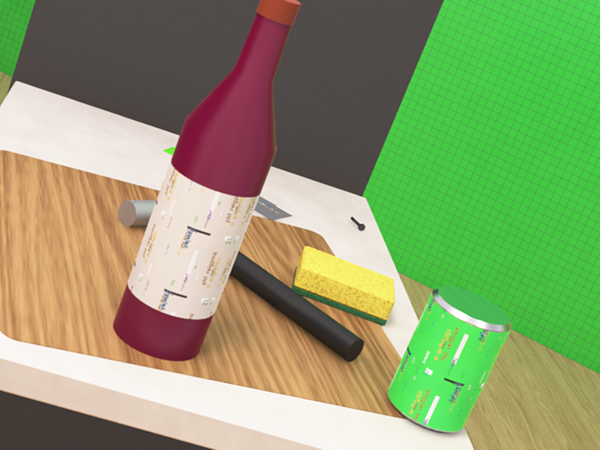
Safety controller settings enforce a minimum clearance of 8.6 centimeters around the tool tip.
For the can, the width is 7.3 centimeters.
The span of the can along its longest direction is 12.5 centimeters.
